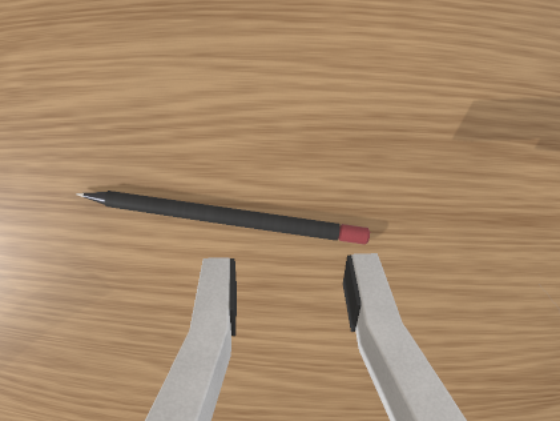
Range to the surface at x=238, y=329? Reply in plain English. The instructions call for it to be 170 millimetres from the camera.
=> Somewhere near 221 millimetres.
